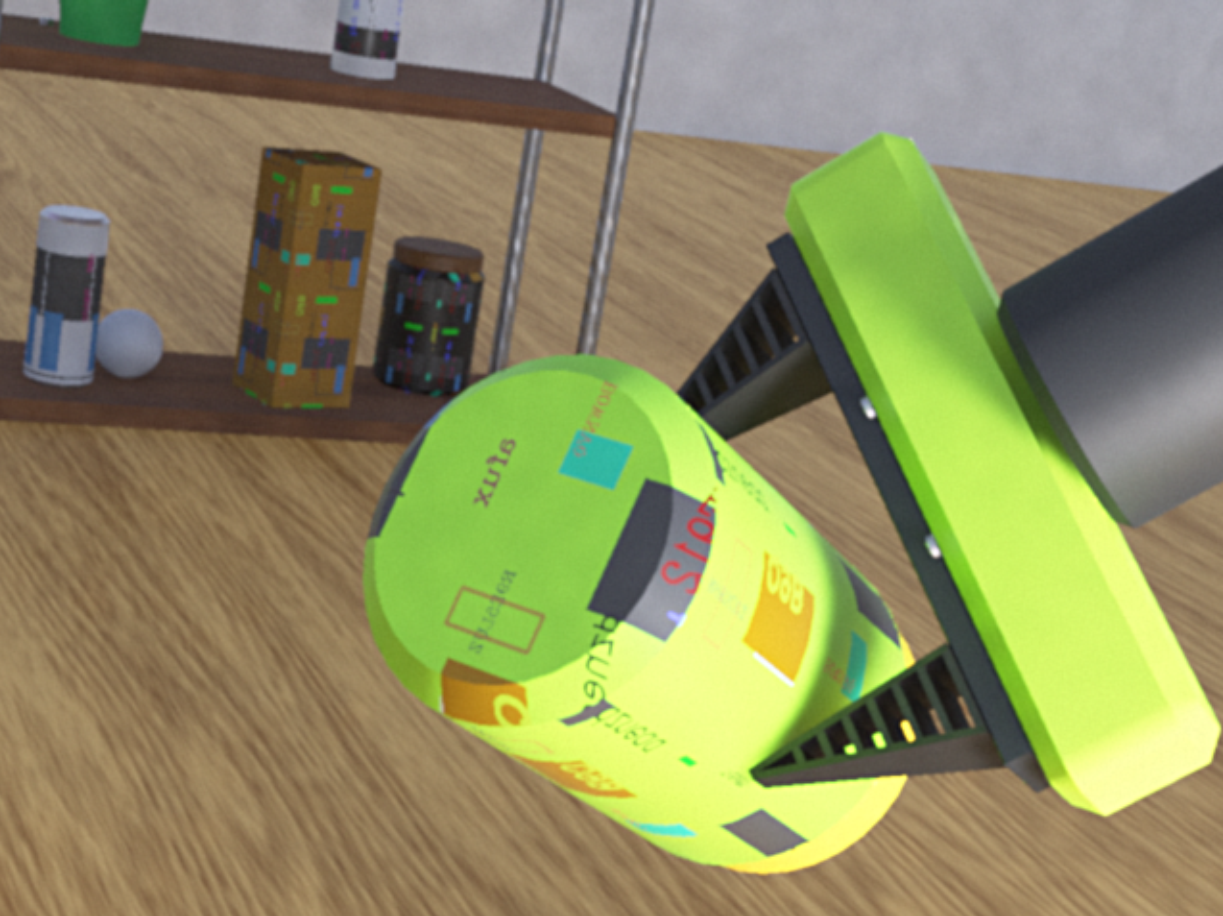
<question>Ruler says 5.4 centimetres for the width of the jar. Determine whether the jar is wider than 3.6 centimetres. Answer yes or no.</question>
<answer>Yes.</answer>
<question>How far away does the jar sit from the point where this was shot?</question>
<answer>~34.7 centimetres.</answer>
